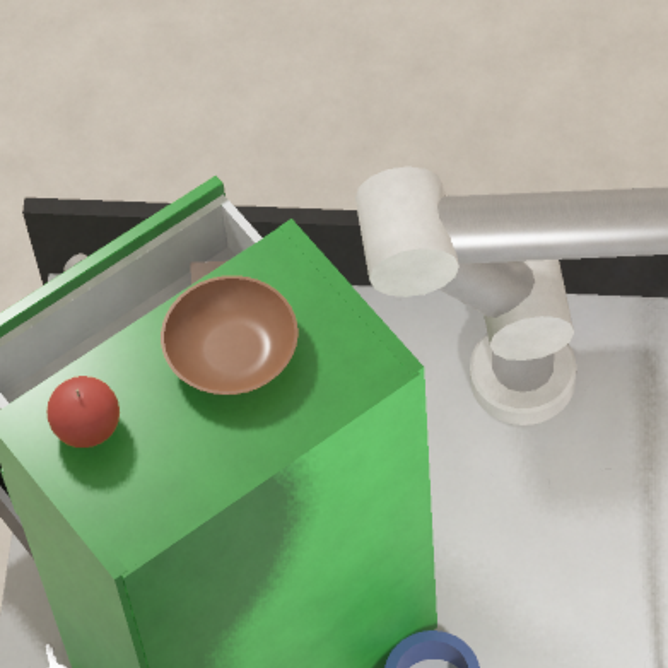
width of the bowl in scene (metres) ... 0.12
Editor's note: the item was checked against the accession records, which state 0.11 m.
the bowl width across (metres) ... 0.11
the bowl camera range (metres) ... 2.29
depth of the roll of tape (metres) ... 2.72
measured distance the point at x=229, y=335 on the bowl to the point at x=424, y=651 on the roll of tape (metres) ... 0.53
